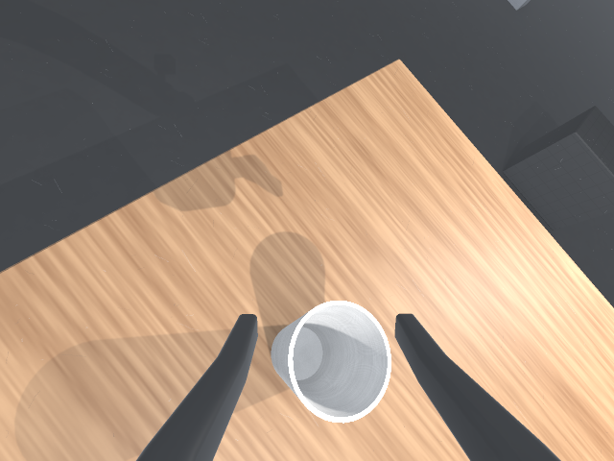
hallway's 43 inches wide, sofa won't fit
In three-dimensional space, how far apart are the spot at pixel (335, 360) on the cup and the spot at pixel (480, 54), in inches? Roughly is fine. Looks like 87 inches.
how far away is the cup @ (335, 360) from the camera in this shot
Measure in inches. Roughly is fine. The depth is 11 inches.
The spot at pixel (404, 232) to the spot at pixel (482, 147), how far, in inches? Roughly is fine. Just about 58 inches.
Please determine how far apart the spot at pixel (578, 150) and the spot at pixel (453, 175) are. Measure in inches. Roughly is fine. Roughly 50 inches in a straight line.
